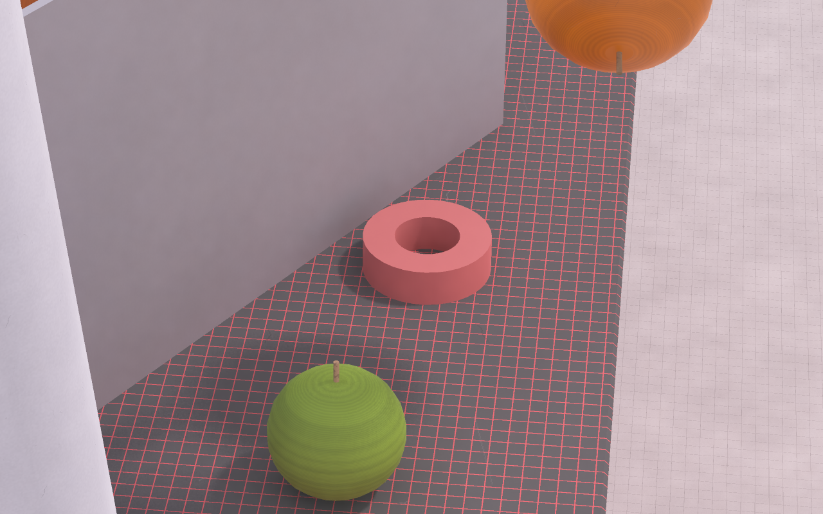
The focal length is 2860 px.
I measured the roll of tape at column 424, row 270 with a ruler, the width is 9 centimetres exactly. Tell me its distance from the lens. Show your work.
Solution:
Actual size ≈ 9.0 cm (as stated)
Edges: (362, 252), (490, 252)
Size in pixels = 490 - 362 = 128 px
Depth = focal length × actual size / size in pixels = 2860 × 9.0 / 128 = 201.1 cm
